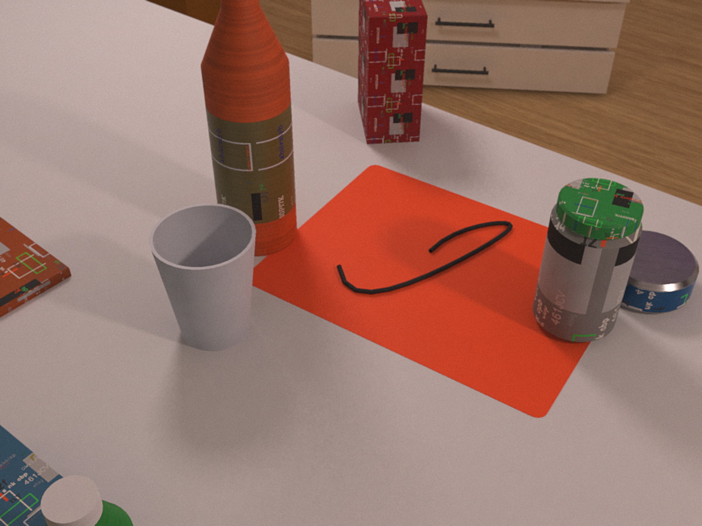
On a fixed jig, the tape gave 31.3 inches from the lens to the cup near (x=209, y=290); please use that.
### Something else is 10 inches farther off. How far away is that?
41.3 inches.

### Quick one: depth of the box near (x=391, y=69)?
42.8 inches.

